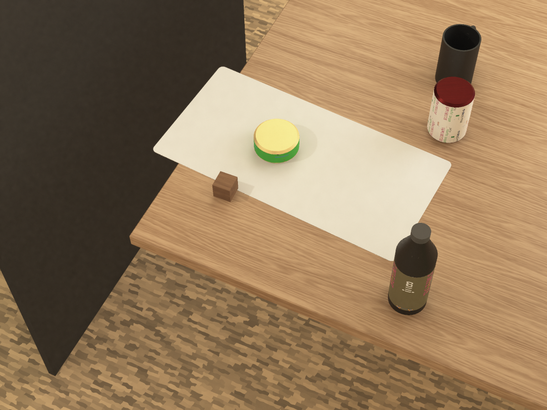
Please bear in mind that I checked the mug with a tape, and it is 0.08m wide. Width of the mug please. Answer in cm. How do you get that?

Real span = 8.0 cm (your figure)
Answer: 8.0 cm
